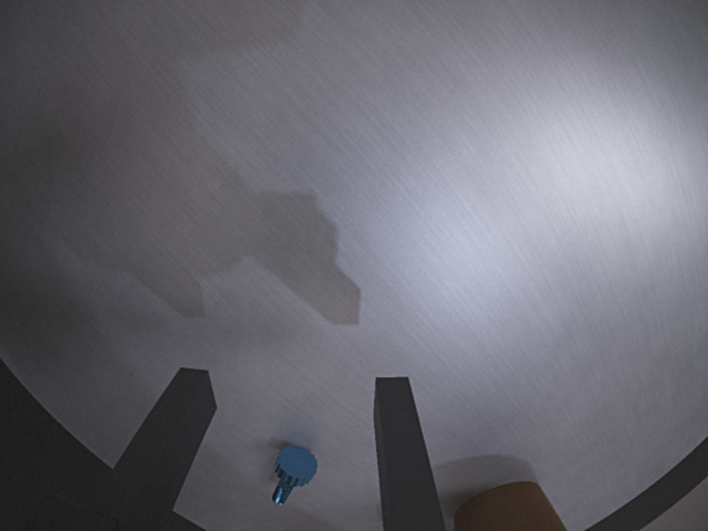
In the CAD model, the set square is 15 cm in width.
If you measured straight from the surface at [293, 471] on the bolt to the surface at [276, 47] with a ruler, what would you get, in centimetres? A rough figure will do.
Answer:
16 cm
